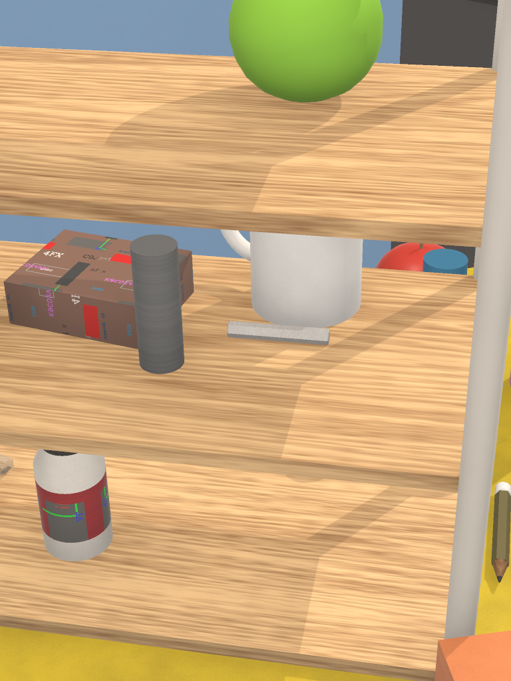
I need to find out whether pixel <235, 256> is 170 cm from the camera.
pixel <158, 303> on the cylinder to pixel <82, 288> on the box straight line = 6.6 cm.
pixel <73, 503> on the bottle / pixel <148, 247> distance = 17.1 cm.
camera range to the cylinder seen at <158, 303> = 62.6 cm.
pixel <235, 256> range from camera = 138.5 cm.
